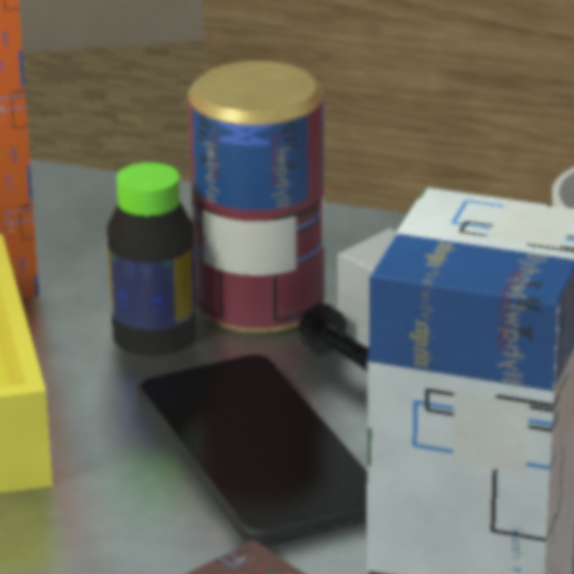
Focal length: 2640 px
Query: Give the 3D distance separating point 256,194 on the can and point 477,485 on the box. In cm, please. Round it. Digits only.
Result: 36
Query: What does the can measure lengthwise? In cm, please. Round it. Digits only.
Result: 13
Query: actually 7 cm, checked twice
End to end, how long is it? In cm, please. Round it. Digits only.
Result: 7
